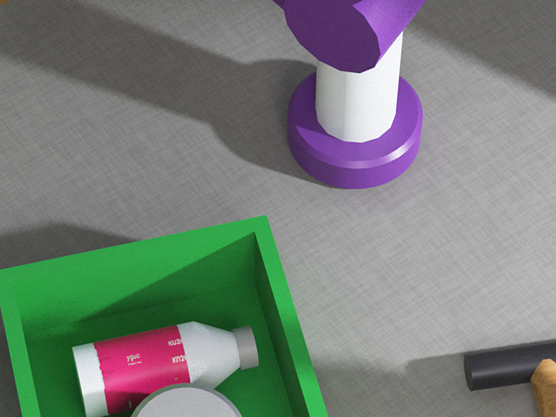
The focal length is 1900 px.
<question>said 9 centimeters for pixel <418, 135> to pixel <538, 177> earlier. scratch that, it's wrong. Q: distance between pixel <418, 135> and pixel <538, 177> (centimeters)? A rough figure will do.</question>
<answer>10</answer>
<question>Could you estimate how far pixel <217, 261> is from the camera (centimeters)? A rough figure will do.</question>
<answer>138</answer>
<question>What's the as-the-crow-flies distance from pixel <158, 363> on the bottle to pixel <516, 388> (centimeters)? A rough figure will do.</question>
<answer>26</answer>
